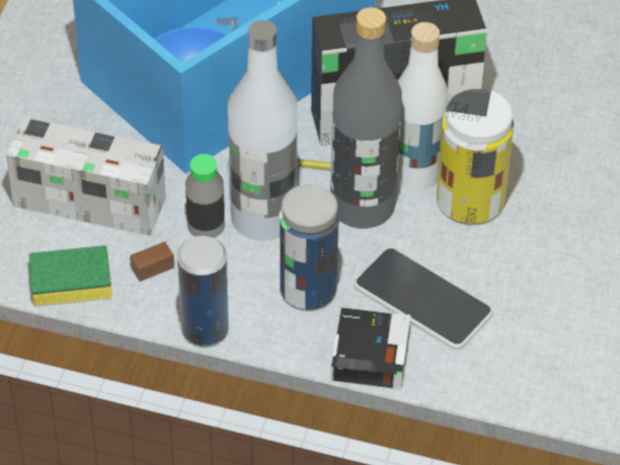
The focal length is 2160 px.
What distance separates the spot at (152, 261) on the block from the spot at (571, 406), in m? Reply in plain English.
Estimated: 0.49m.

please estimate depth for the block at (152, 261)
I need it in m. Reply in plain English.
2.42m.

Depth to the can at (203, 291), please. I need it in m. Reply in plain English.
Close to 2.29m.

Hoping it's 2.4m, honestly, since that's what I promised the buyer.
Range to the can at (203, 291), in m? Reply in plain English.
The depth is 2.29m.

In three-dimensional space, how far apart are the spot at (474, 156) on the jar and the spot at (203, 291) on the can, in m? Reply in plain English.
About 0.35m apart.

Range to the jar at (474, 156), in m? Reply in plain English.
2.4m.

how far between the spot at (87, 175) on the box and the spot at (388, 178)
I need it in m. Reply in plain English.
approx 0.34m

